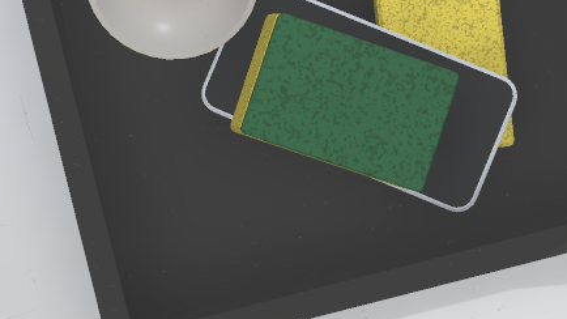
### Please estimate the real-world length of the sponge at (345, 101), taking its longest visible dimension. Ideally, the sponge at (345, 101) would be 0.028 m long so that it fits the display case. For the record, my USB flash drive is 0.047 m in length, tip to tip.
roughly 0.098 m

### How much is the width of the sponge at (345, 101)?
roughly 0.061 m

